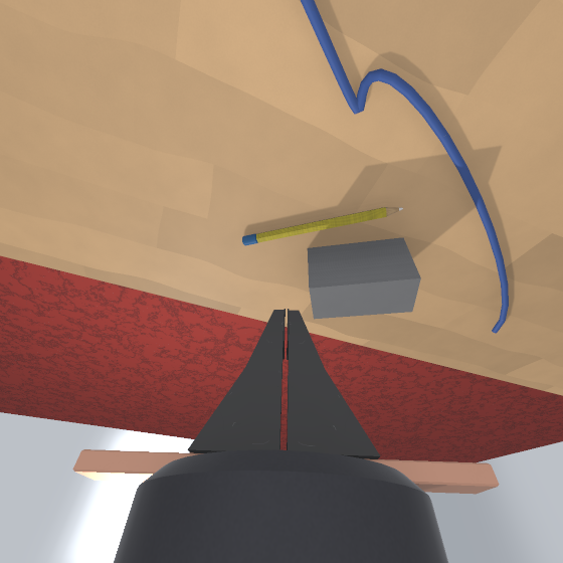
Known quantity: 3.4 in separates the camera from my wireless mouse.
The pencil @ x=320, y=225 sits 9 in from the camera.
